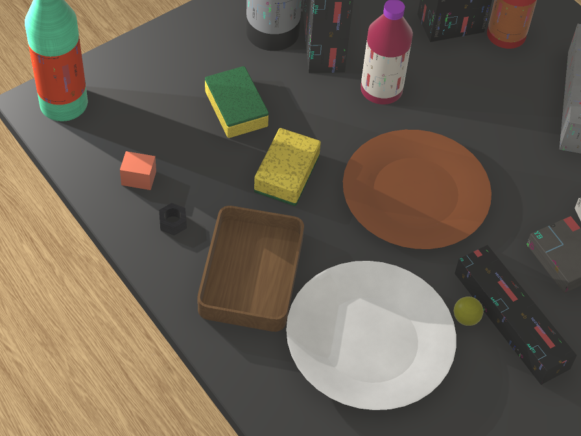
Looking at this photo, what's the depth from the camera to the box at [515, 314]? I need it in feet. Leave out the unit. 5.5
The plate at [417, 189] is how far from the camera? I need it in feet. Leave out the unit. 6
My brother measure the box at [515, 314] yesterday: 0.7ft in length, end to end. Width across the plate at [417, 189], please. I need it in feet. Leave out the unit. 0.8
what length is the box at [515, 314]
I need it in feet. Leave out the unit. 0.7
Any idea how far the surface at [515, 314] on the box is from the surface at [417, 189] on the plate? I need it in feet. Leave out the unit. 0.9
